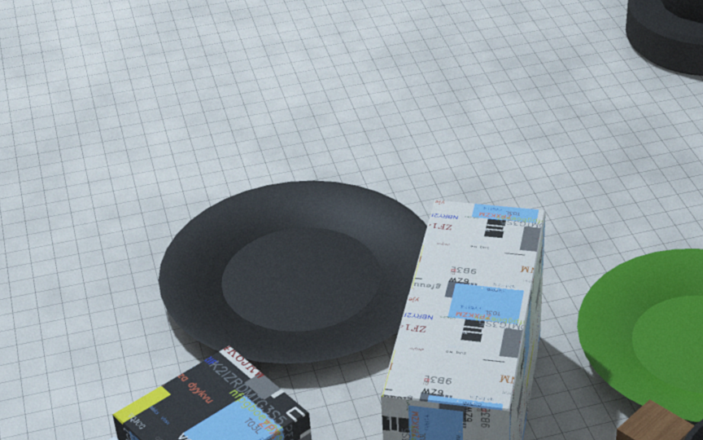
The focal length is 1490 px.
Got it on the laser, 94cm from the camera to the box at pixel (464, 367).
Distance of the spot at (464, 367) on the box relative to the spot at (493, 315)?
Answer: around 5.3cm
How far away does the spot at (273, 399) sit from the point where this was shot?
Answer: around 105.1cm
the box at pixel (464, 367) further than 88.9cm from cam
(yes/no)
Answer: yes
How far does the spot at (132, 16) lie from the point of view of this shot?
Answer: around 154.6cm
